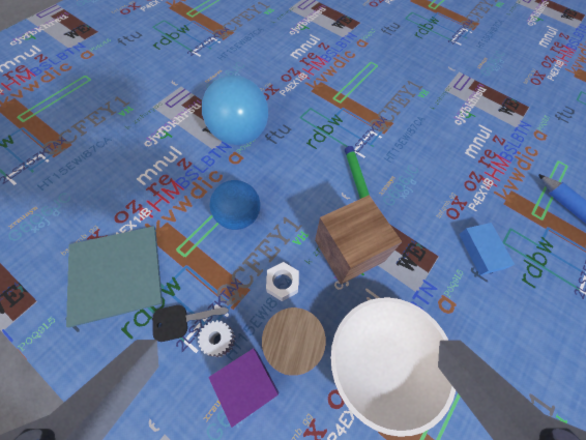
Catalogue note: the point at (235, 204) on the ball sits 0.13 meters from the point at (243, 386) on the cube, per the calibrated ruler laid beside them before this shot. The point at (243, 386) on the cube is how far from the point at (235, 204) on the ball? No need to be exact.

0.13 meters

